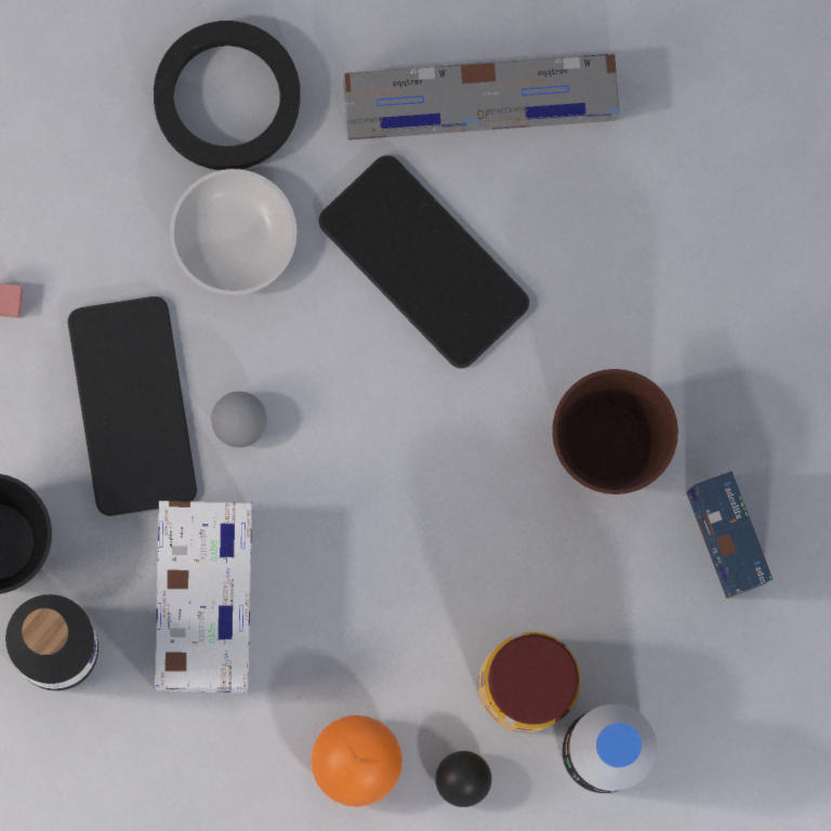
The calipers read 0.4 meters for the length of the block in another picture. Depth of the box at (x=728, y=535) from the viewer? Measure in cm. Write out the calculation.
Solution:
Actual span: about 8.1 cm
Edges: (708, 479), (749, 588)
Span in pixels = sqrt((749 - 708)^2 + (588 - 479)^2) = 116 px
Focal length: about 5020 px
Depth = focal length * actual span / span in pixels = 5020 * 8.1 / 116 = 350.5 cm
